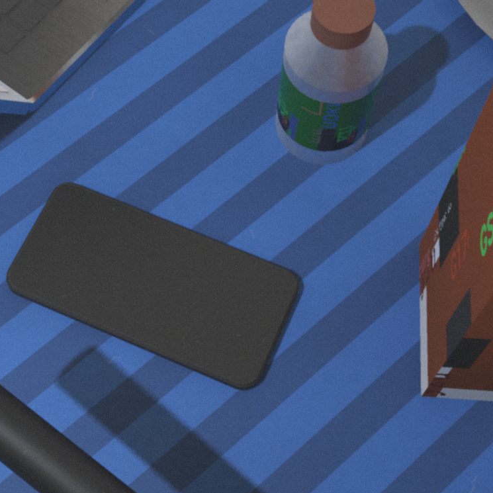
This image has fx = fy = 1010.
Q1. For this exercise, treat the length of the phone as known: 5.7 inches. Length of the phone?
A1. 5.7 inches, as you mentioned.

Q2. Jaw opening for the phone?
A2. 2.8 inches wide.

